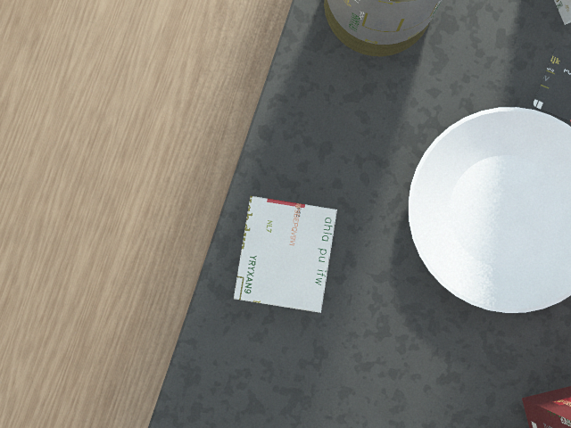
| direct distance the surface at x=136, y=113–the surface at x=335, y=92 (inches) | 35 |
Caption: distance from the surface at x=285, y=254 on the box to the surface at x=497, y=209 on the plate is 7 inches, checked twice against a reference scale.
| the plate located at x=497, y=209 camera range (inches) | 32 |
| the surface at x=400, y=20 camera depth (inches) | 28 |
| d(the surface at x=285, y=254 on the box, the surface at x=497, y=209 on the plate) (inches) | 7 |
